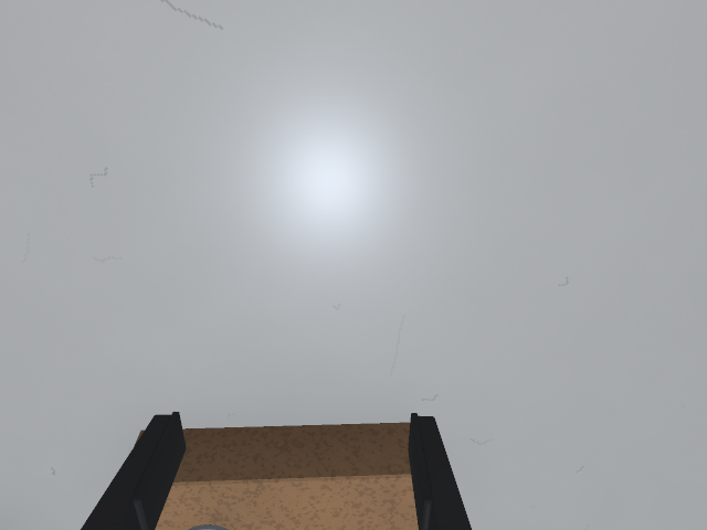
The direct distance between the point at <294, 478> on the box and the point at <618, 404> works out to 5.3 inches.
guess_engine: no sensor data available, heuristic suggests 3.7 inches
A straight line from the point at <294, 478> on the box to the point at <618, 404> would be 5.3 inches long.
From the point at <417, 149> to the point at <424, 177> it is 0.4 inches.
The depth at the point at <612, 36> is 5.2 inches.
